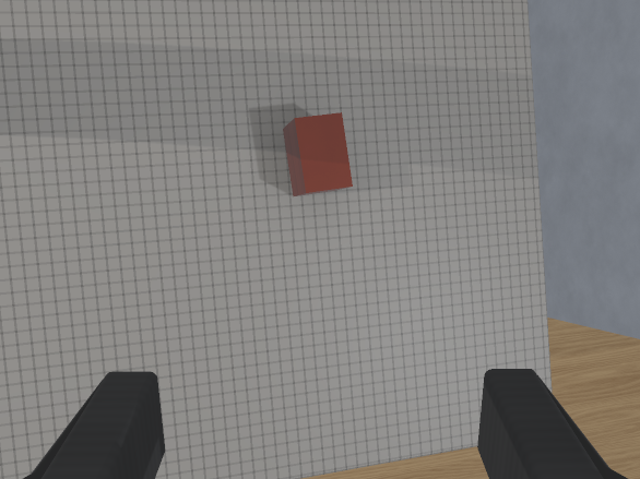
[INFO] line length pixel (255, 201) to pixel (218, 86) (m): 0.085
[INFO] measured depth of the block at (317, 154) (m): 0.404
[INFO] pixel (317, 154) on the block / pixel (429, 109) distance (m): 0.117
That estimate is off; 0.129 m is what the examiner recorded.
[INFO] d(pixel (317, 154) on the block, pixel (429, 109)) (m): 0.129
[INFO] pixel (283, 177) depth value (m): 0.489
